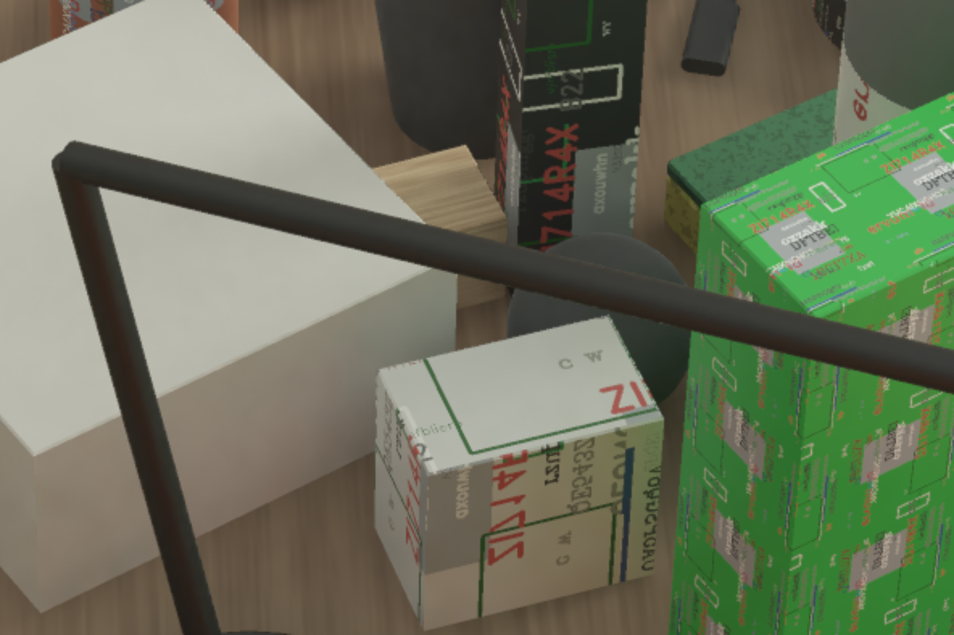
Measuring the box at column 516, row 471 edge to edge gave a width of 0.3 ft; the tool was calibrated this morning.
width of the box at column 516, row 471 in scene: 0.3 ft
